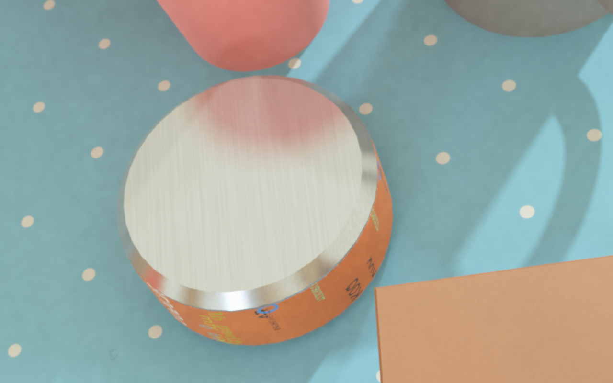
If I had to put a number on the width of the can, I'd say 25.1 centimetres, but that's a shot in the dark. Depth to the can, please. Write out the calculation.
True size ≈ 8.2 cm
Opposite edges: (134, 268), (377, 155)
Size in the image = √((377 − 134)² + (268 − 155)²) = 268 px
Focal length ≈ 1220 px
Distance from the camera = focal length × true size ÷ size in the image = 1220 × 8.2 ÷ 268 = 37.3 cm
